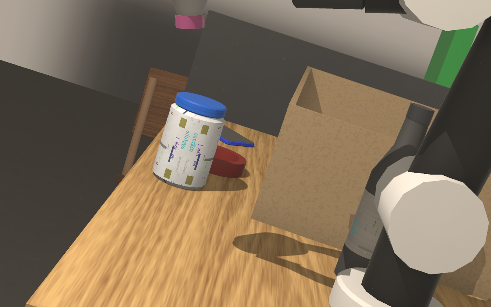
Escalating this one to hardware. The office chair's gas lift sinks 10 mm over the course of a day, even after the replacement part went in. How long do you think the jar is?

Roughly 137 mm

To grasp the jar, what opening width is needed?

Roughly 79 mm

